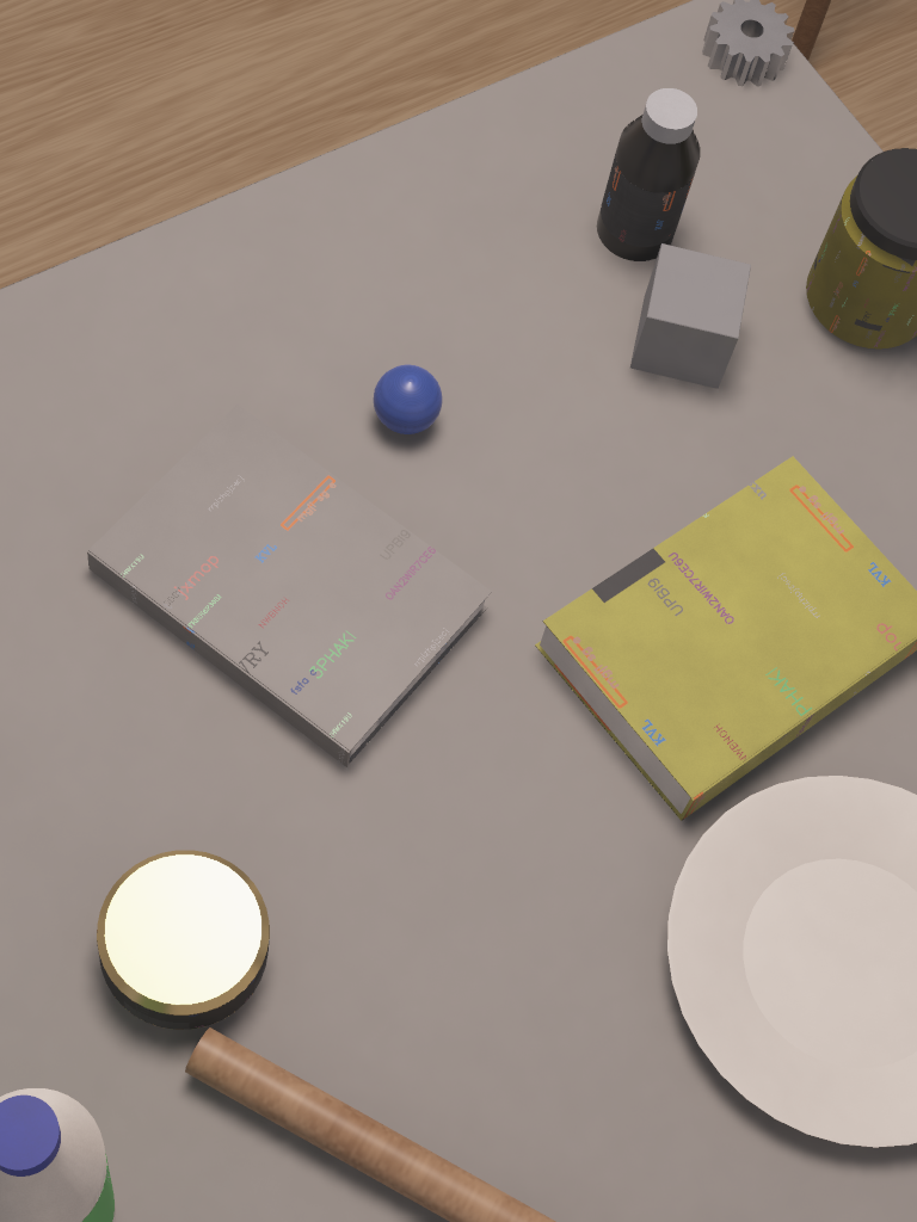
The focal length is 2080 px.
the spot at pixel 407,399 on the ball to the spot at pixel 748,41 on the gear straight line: 37 cm.
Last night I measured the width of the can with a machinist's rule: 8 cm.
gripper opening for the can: 8 cm.
